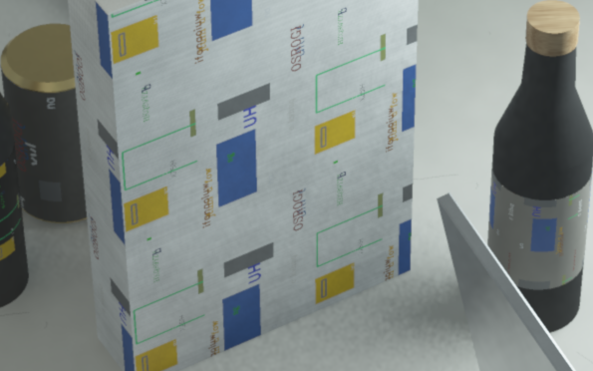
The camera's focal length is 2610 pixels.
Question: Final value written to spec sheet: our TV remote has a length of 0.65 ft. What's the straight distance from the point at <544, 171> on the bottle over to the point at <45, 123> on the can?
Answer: 1.1 ft

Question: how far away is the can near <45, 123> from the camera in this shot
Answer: 5.4 ft

